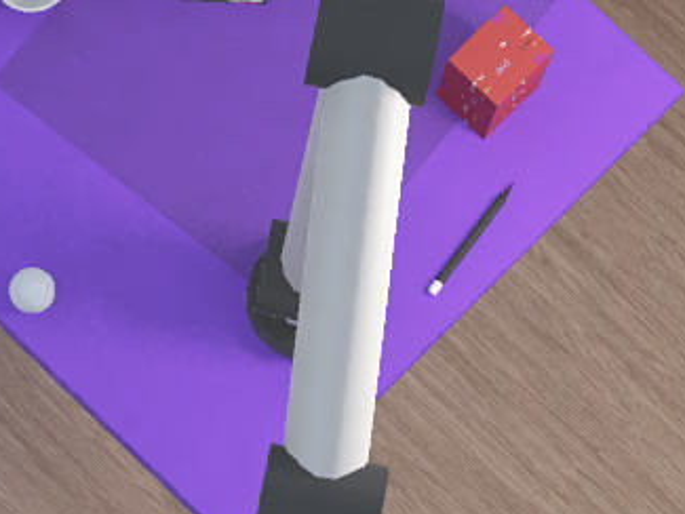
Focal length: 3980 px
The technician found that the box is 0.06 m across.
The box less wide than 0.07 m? yes
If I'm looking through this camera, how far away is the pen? roughly 2.91 m
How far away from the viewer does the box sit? roughly 2.85 m
